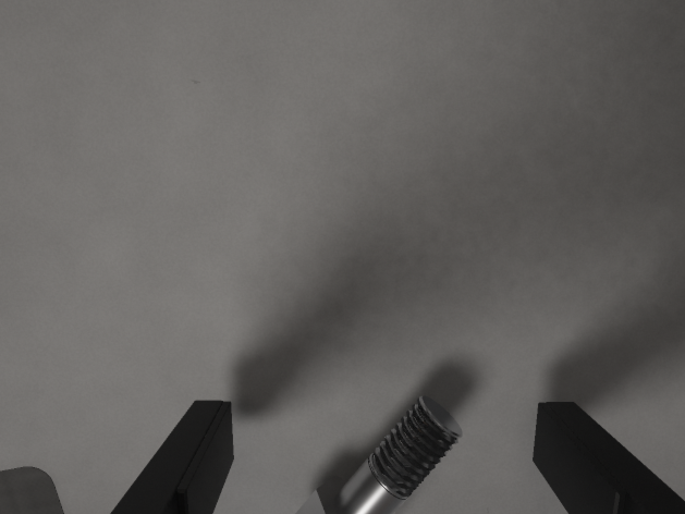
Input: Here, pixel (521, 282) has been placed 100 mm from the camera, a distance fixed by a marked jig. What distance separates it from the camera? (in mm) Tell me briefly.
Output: 100 mm, going by the figure you gave.
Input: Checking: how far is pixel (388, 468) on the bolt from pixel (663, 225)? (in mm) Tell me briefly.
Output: 86 mm
